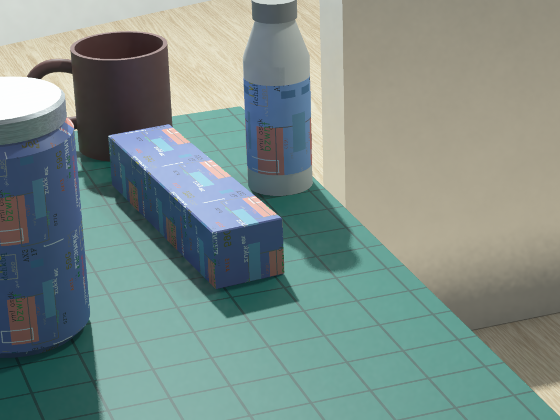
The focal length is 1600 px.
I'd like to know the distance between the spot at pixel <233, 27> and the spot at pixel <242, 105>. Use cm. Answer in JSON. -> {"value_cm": 59.7}
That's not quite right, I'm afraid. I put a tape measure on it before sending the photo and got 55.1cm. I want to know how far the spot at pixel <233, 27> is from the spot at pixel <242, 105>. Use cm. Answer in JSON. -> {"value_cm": 55.1}
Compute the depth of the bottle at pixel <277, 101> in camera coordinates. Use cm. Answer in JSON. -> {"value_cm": 97.3}
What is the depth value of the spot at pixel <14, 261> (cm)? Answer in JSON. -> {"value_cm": 78.7}
